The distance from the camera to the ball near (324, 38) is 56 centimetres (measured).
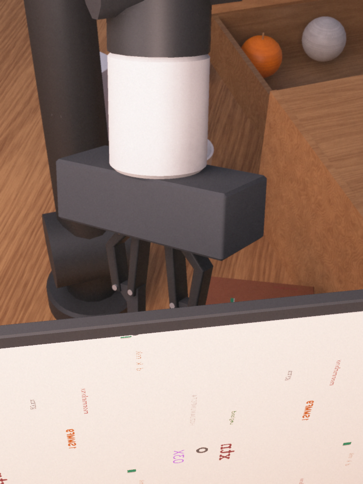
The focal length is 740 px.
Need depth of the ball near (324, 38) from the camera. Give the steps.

Distance from the camera = 56.0 cm (given)
Answer: 56.0 cm
